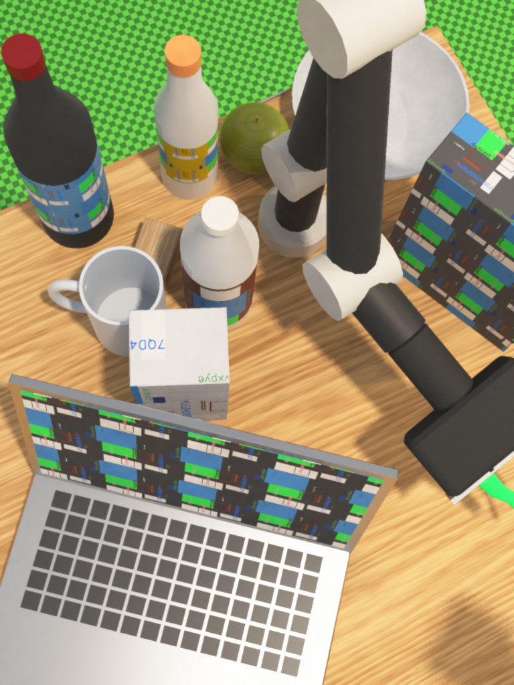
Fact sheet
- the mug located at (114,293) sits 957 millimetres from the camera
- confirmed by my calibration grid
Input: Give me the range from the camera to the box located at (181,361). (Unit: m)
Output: about 0.781 m
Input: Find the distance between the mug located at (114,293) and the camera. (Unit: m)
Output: 0.957 m
